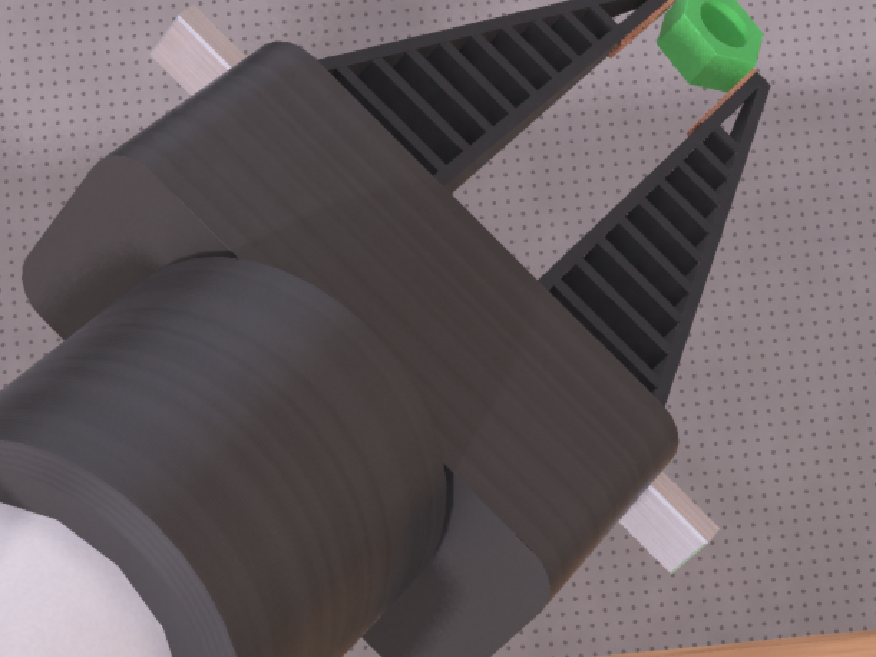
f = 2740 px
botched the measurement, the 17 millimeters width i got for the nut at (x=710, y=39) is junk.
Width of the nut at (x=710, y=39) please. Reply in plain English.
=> I'd say 21 millimeters.
